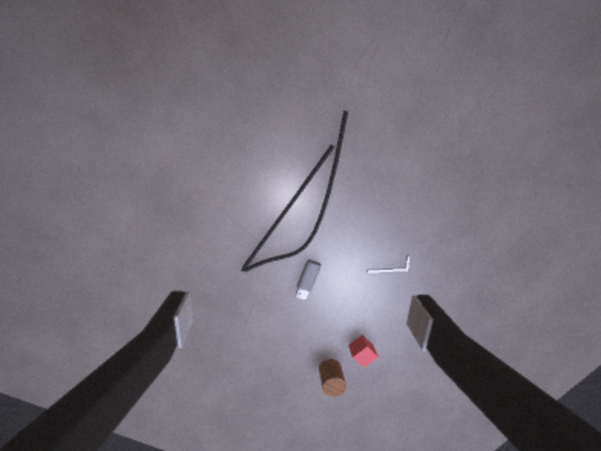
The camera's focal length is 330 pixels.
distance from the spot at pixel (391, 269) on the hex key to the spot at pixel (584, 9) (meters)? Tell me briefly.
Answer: They're about 0.274 metres apart.
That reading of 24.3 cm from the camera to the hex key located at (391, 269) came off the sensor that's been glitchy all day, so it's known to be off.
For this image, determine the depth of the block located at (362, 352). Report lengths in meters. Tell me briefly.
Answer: That's 0.373 metres.
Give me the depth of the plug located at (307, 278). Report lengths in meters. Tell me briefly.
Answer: The depth is 0.35 metres.
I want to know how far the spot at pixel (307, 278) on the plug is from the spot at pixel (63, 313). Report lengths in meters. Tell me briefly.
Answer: 0.276 metres
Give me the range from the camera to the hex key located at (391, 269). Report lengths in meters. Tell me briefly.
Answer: About 0.363 metres from the camera.
